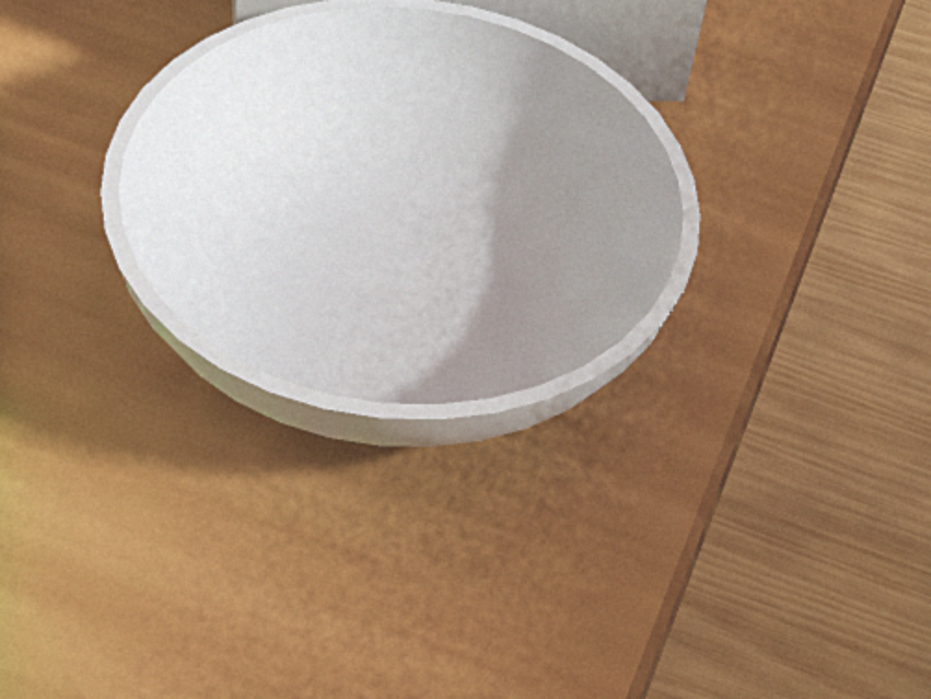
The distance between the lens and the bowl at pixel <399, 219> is 366 mm.
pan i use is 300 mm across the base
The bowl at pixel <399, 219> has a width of 103 mm.
